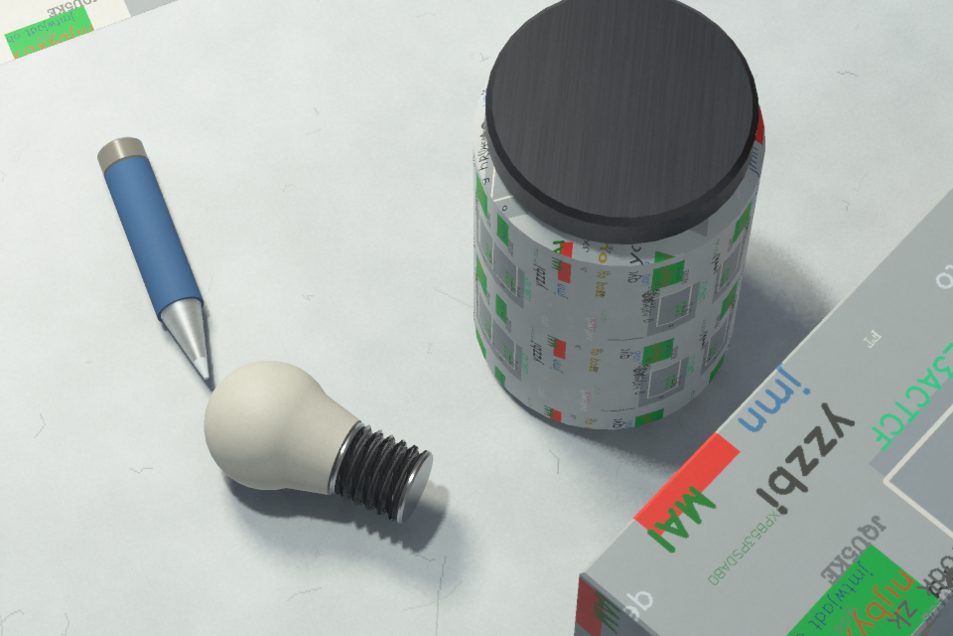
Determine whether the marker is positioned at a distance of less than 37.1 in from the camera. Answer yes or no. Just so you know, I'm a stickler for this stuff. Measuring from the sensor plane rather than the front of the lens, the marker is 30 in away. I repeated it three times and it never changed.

yes

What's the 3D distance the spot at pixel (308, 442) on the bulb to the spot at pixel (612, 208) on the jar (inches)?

roughly 4.4 in

